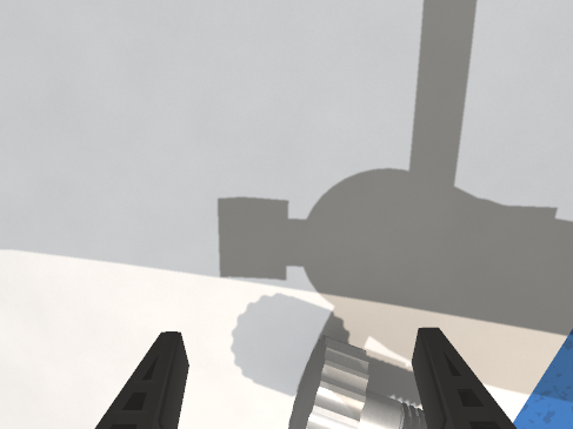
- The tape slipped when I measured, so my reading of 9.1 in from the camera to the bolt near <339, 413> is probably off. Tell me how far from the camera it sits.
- 6.6 in, roughly.
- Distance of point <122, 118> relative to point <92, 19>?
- I get 1.4 in.
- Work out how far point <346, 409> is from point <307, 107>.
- Straight line: 4.2 in.
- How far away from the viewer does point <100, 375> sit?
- Approximately 9.1 in.
